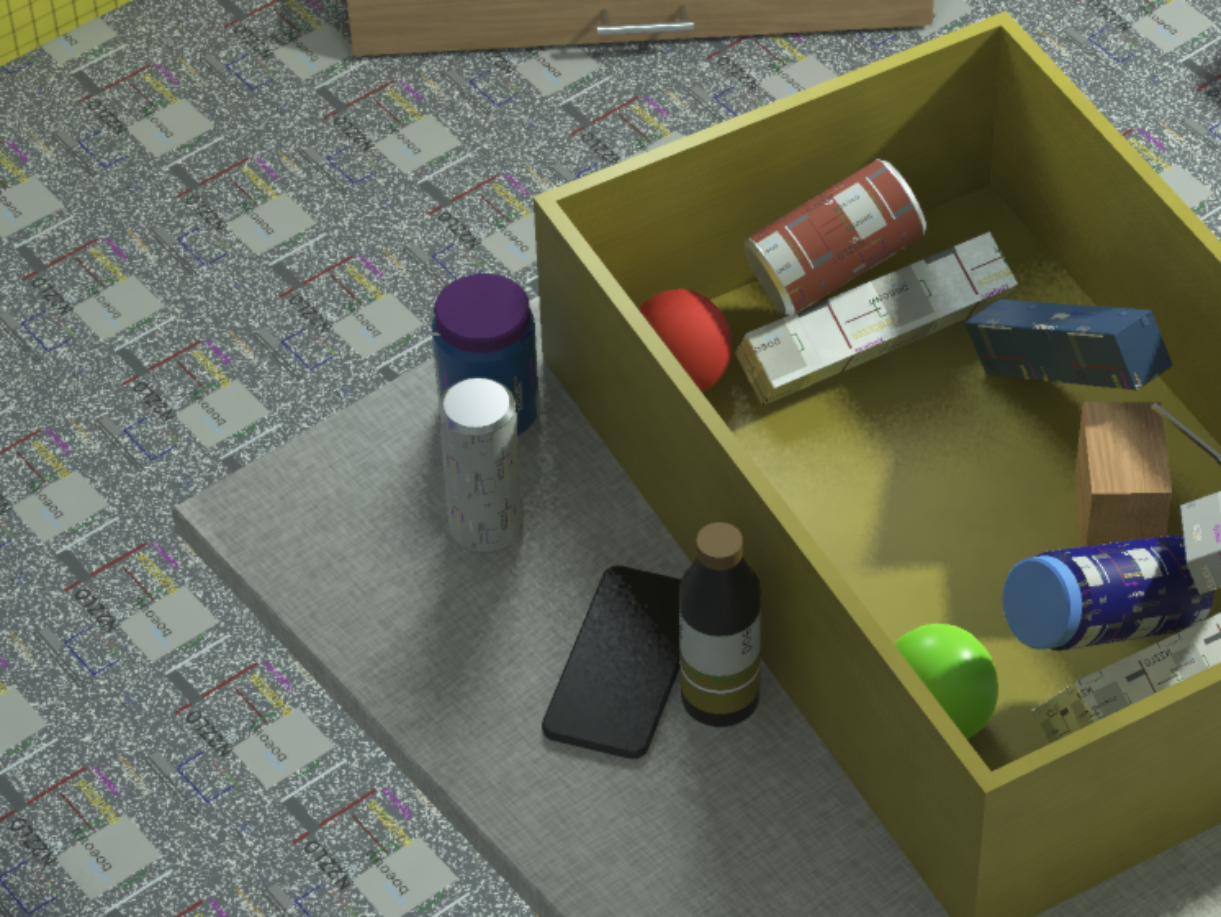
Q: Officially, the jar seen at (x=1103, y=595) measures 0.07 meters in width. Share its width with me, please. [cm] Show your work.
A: Physical size ≈ 7.0 cm, as given
There's nothing to calculate: the width is 7.0 cm.
